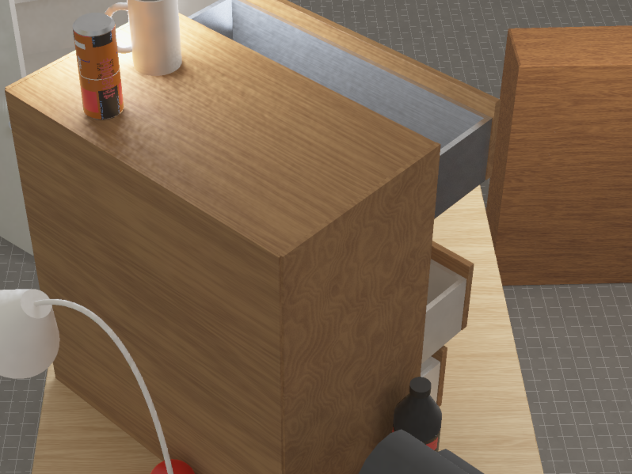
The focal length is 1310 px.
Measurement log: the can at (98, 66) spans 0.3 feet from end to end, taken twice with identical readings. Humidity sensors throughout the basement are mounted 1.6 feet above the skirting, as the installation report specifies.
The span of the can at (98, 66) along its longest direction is 0.3 feet.
